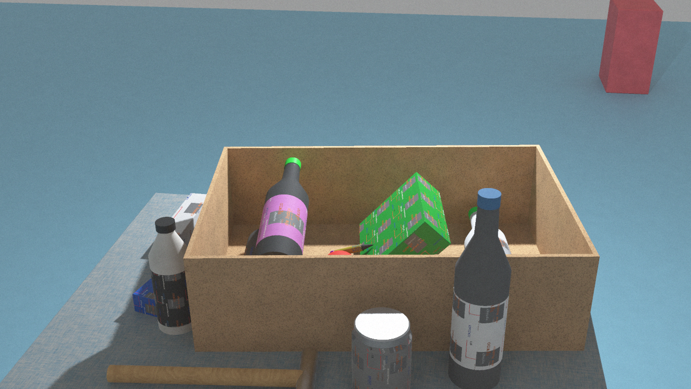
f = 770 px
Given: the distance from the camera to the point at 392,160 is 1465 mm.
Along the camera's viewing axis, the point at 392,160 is 1465 mm out.
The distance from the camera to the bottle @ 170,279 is 1174 mm.
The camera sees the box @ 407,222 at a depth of 1281 mm.
